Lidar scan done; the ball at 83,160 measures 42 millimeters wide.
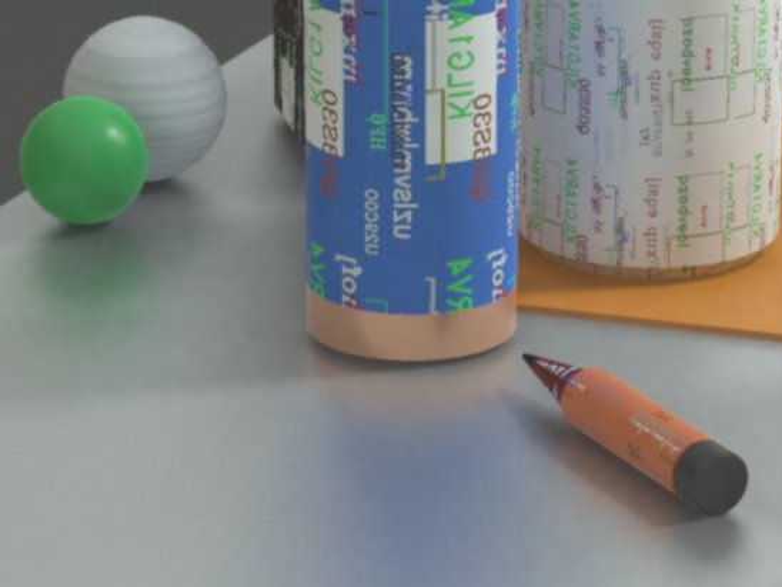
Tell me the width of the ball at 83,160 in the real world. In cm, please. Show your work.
True span: about 4.2 cm (as stated)
No estimate is needed, so the answer is 4.2 cm.
